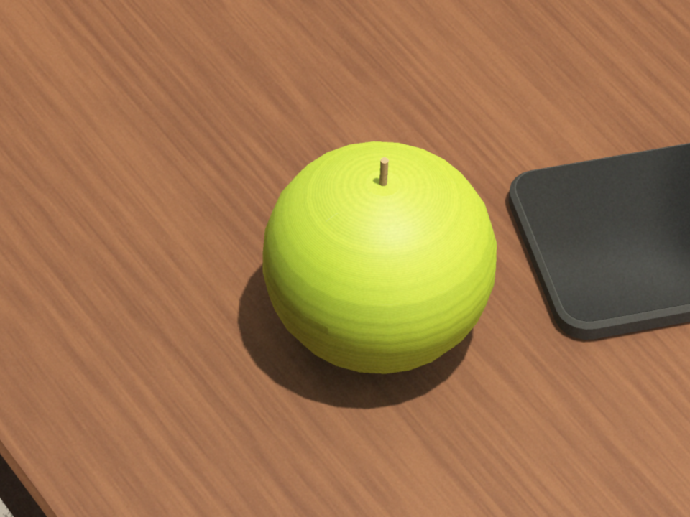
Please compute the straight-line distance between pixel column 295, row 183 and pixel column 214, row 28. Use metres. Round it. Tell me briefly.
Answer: roughly 0.14 m
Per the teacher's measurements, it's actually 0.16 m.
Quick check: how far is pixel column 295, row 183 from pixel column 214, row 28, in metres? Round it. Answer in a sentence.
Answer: It comes to 0.16 m.
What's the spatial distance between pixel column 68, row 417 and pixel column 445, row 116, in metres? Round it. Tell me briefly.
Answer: 0.2 m
